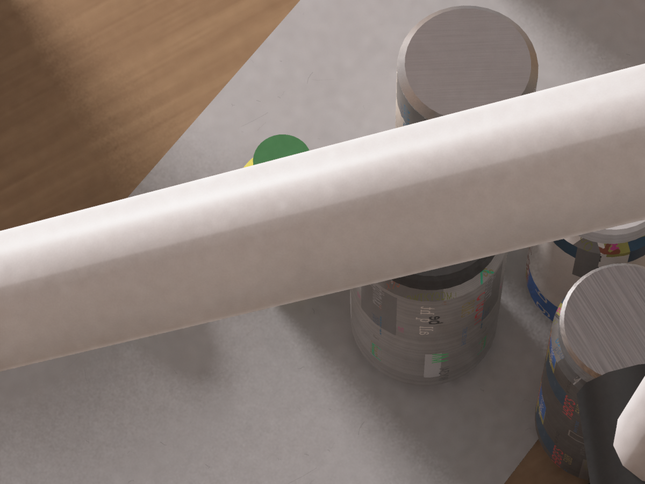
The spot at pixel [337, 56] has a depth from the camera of 1.342 metres.
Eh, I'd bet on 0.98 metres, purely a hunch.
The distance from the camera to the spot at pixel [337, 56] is 1.342 metres.
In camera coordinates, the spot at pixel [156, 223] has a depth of 0.787 metres.
